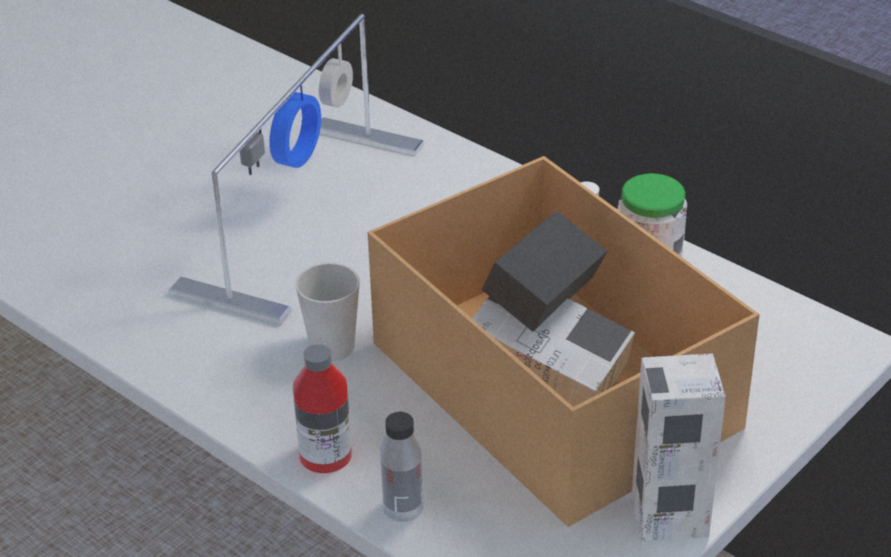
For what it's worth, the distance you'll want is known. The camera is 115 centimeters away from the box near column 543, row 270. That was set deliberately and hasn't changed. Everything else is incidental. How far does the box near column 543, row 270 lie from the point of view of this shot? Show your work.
Distance from the camera = 115.0 cm, as given
There's nothing to calculate: the depth is 115.0 cm.
